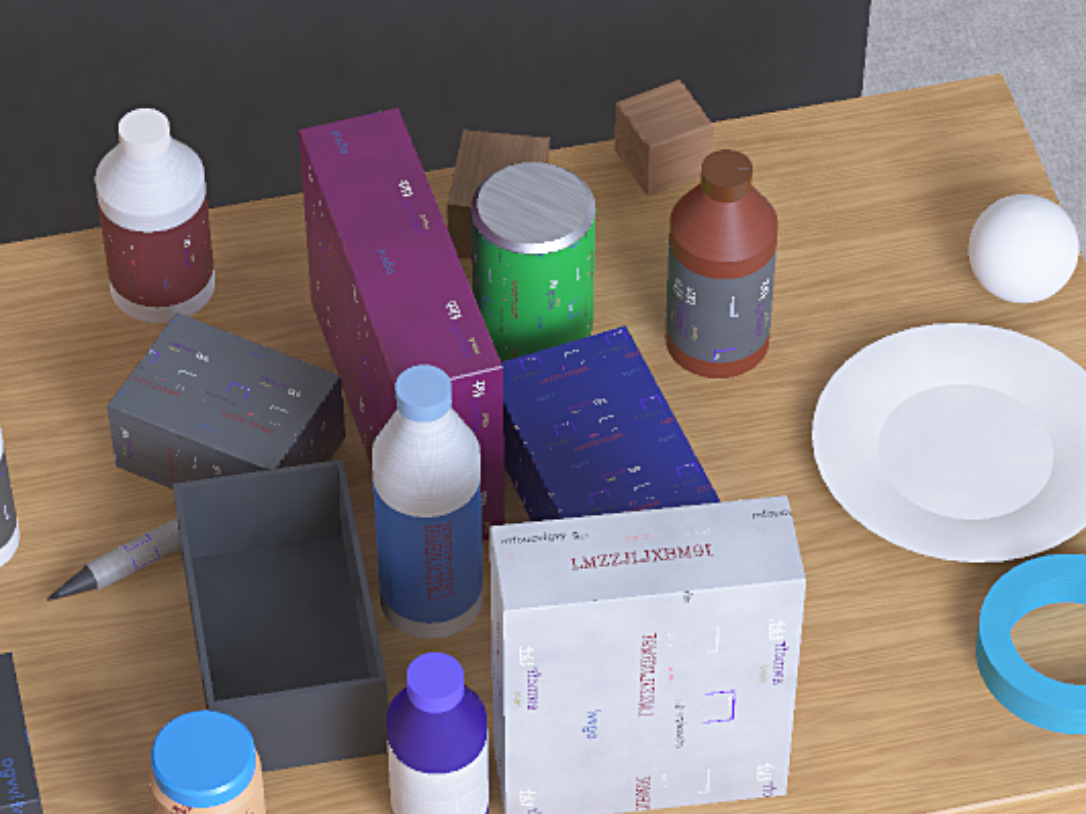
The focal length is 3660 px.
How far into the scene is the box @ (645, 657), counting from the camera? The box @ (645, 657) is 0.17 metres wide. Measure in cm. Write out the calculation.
True size = 17.0 cm (from the question)
Endpoints: (493, 676), (798, 644)
Size in pixels = √((798 − 493)² + (676 − 644)²) = 307 px
Depth = focal length × true size ÷ size in pixels = 3660 × 17.0 ÷ 307 = 202.7 cm
